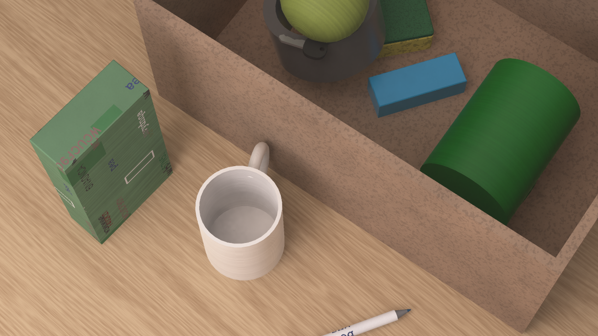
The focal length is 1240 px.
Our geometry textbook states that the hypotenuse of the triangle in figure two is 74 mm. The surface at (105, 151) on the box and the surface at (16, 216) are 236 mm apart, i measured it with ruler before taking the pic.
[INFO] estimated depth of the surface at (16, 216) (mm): 1440
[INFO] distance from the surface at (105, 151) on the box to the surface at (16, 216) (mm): 236
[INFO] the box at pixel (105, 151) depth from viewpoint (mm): 1259
